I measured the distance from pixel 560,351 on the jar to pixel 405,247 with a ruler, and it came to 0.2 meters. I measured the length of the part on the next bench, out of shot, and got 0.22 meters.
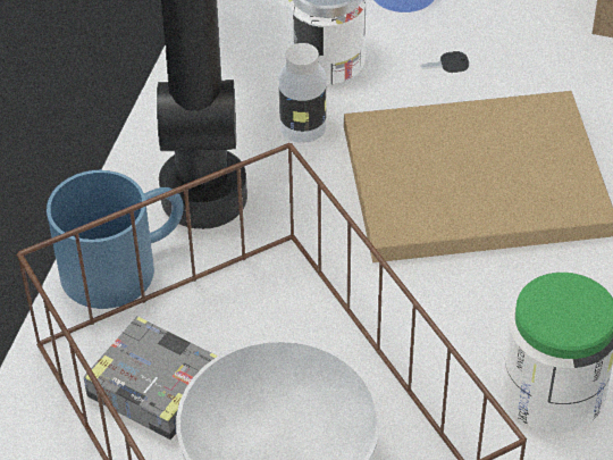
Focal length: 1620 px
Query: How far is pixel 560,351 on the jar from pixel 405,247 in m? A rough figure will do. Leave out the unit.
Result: 0.2
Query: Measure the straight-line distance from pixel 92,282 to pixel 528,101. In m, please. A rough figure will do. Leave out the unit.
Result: 0.4
